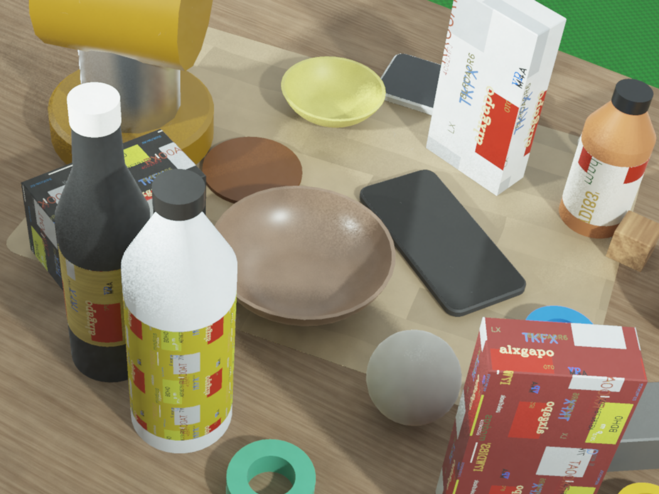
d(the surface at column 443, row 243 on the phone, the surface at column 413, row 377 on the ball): 0.192 meters.
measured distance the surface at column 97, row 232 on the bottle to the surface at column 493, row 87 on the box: 0.372 meters.
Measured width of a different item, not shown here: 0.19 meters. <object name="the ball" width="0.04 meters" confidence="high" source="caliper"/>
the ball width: 0.04 meters.
